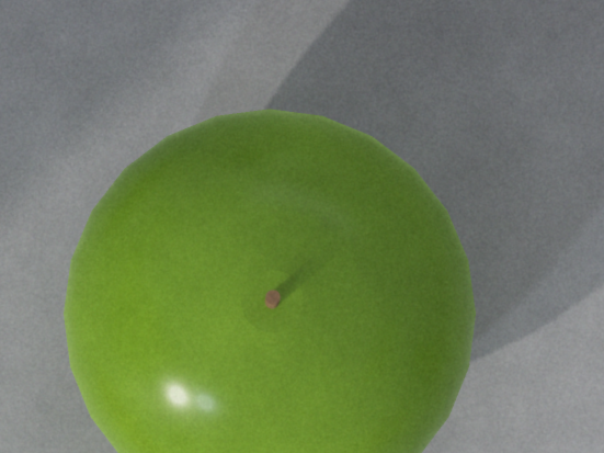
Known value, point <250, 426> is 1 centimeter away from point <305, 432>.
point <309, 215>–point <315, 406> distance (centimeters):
3.4
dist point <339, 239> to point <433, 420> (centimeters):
4.2
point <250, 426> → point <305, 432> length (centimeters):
1
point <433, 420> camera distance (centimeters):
55.2
